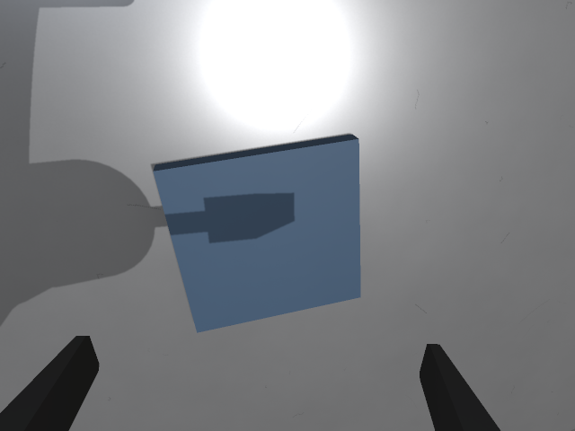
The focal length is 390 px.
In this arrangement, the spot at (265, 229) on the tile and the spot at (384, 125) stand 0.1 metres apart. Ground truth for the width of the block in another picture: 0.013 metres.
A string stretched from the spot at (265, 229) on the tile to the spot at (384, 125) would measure 0.1 metres.
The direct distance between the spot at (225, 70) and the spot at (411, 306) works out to 0.23 metres.
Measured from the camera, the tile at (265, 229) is 0.25 metres away.
